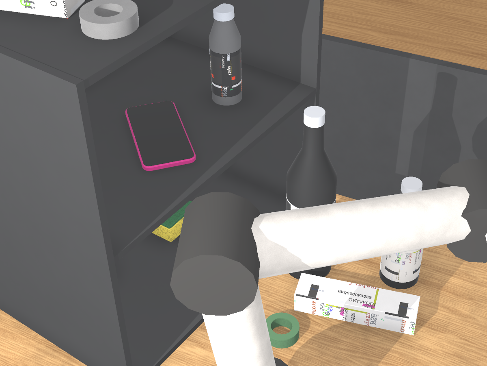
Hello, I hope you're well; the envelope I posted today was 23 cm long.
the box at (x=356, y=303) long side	18.4 cm
